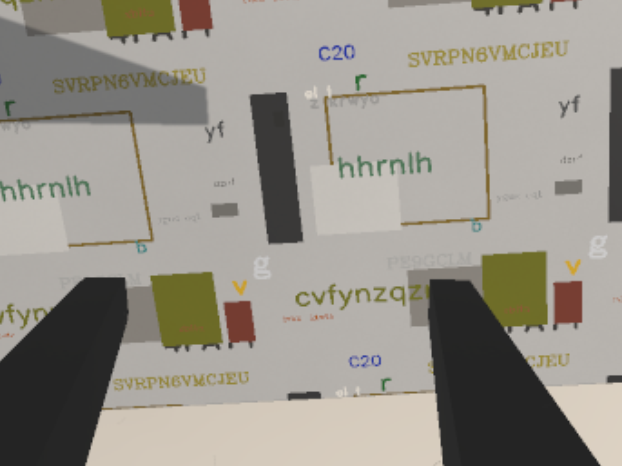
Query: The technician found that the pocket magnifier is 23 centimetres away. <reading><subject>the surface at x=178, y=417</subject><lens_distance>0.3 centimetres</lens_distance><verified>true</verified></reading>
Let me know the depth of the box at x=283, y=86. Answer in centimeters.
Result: I'd estimate 20.7 centimetres.
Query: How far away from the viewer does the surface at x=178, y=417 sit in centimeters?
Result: 0.3 centimetres can't be right. It looks like about 26.9 centimetres.
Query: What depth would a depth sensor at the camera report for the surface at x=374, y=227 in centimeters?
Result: Somewhere near 21.9 centimetres.
